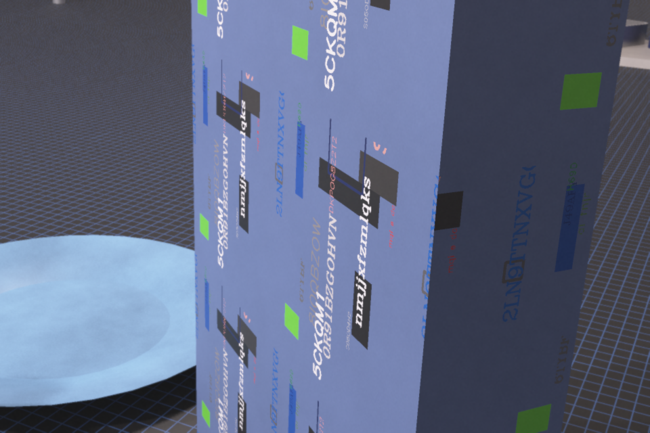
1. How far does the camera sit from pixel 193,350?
Approximately 51.4 centimetres
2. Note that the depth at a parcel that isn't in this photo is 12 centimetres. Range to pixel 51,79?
Approximately 127.1 centimetres
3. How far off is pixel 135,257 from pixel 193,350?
Approximately 15.3 centimetres
